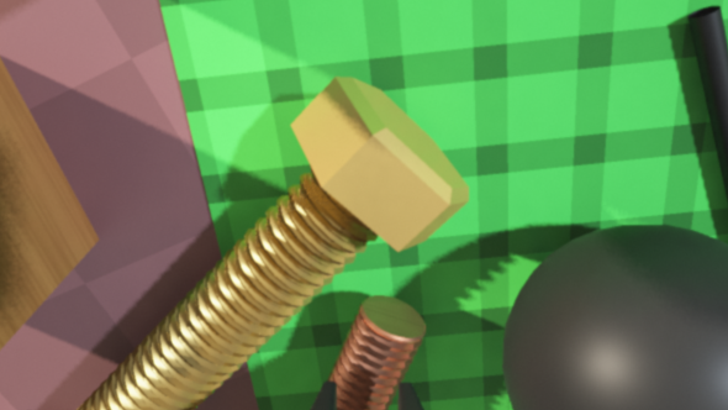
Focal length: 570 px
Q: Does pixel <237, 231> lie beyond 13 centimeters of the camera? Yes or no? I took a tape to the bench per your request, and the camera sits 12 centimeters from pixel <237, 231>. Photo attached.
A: No.
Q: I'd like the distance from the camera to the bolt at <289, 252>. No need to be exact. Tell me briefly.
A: Depth: 10 centimeters.
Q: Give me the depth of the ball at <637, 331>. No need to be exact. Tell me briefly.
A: Depth: 8 centimeters.
